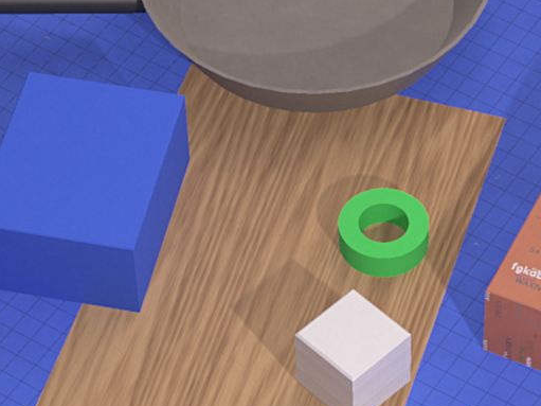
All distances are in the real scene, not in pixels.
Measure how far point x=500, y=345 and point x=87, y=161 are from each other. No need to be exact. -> approx. 0.3 metres
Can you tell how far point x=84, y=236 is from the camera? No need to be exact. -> approx. 1.7 metres
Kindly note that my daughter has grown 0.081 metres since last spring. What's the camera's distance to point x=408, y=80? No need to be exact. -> approx. 1.8 metres
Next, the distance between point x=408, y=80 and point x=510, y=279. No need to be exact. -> approx. 0.2 metres
